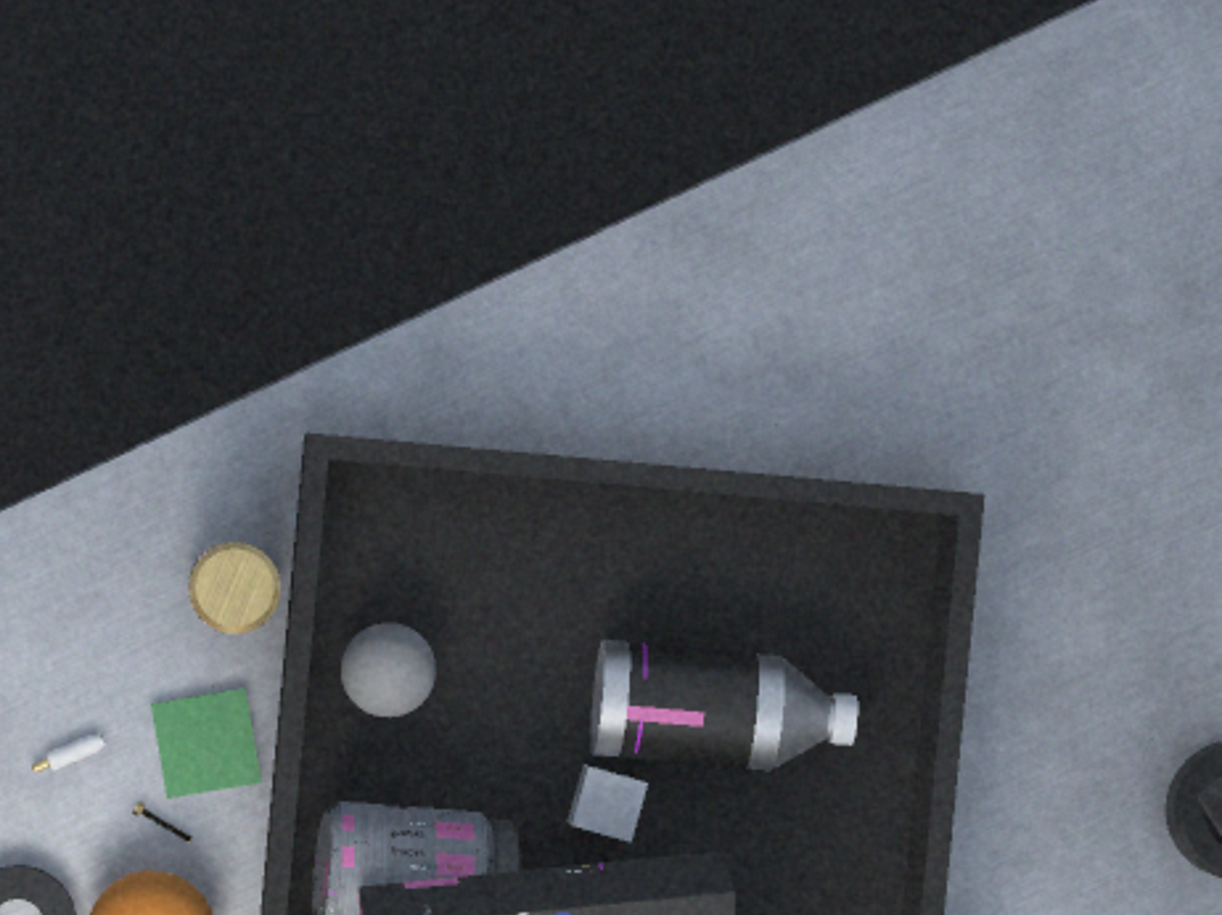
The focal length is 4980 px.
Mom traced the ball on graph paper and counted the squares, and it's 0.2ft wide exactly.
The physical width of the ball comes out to 0.2ft.
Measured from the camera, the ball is 10.7ft away.
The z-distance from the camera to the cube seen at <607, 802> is 10.8ft.
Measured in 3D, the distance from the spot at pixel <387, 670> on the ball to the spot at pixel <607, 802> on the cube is 0.6ft.
